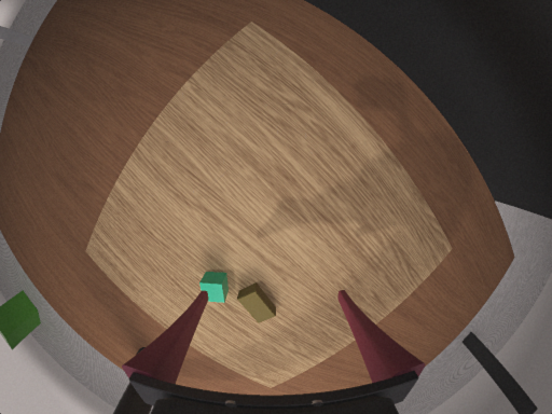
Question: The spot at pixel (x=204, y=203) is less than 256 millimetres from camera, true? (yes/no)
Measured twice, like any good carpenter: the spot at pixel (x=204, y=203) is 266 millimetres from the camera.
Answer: no

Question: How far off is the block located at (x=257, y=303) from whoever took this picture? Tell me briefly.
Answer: It's 275 millimetres away.

